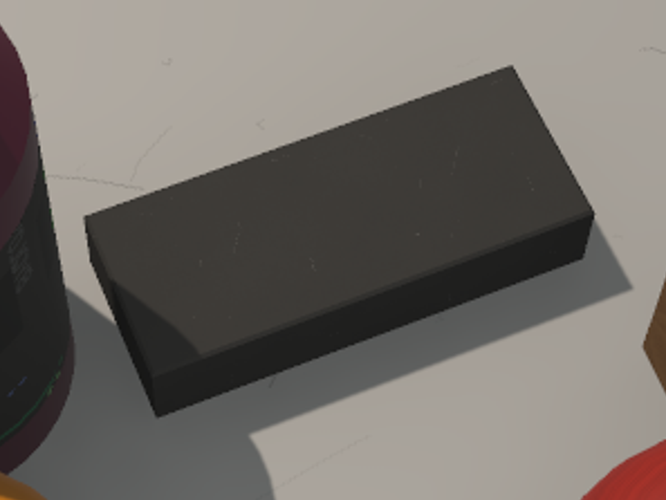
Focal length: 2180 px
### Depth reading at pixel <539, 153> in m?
That's 0.474 meters.

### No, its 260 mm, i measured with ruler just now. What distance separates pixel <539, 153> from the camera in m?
0.26 meters.

